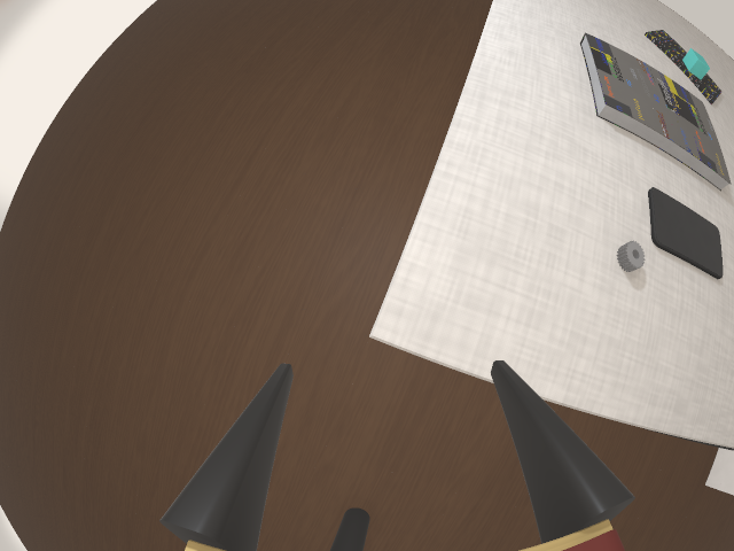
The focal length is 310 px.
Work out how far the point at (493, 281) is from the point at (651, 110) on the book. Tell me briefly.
Around 330 mm.

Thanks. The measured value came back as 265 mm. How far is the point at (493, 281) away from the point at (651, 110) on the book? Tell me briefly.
Straight line: 265 mm.

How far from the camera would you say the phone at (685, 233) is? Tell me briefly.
162 mm from the camera.

